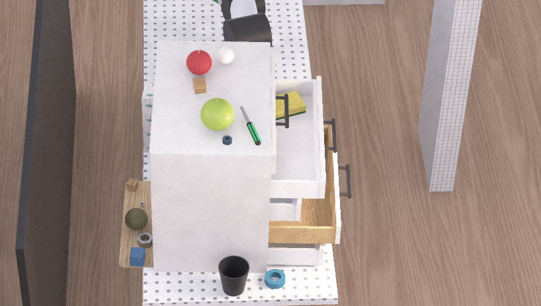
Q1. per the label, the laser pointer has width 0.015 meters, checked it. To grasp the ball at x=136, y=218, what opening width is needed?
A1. 0.06 meters

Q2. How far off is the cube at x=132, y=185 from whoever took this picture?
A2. 4.2 meters

